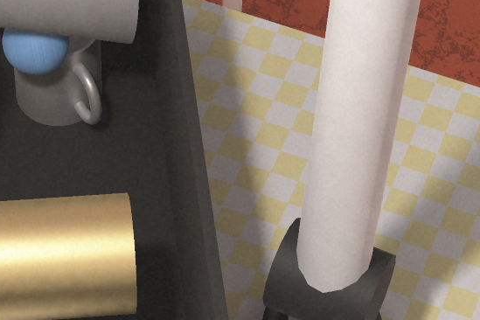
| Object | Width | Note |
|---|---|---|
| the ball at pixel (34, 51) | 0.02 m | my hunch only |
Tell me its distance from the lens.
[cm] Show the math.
Real span ≈ 5.2 cm
Edge pixels: (3, 49), (65, 57)
Apparent span = sqrt((65 - 3)^2 + (57 - 49)^2) = 63 px
Focal length ≈ 1810 px
Distance = focal length * real span / apparent span = 1810 * 5.2 / 63 = 149.4 cm
